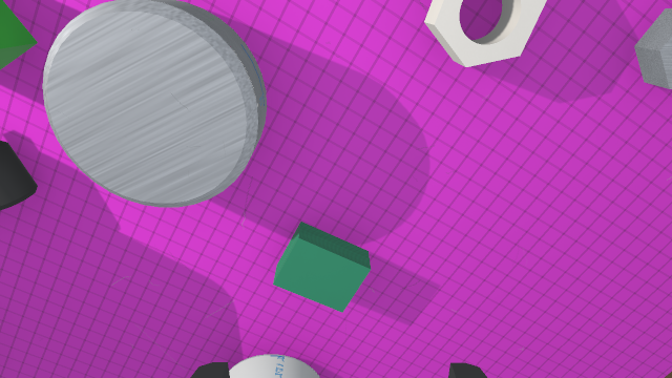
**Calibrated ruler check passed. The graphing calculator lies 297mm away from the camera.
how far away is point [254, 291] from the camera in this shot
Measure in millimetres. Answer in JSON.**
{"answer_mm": 248}

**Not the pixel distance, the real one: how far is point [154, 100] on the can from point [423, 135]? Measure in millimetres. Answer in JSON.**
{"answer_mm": 122}

